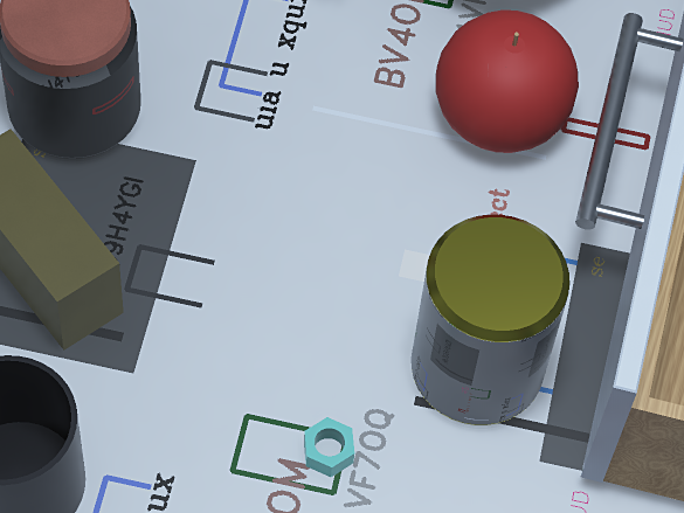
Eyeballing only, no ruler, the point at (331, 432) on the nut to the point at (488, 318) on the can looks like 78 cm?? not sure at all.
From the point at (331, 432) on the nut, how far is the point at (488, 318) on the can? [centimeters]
About 12.8 cm, straight-line.
